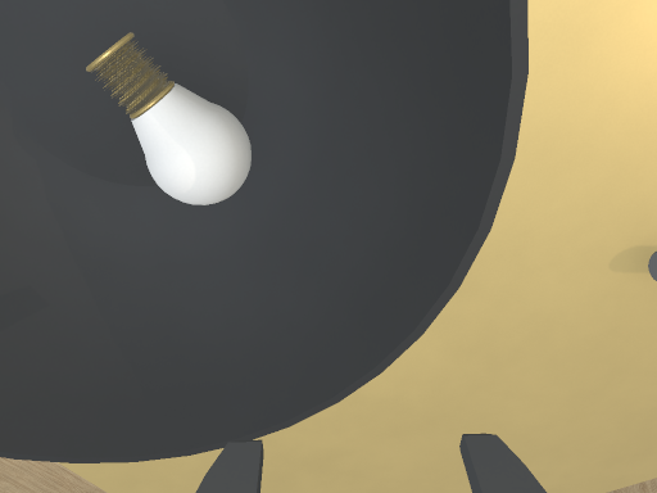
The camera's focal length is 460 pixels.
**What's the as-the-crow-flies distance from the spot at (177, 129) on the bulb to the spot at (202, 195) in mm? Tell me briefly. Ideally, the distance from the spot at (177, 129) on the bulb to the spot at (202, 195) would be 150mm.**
20mm or so.

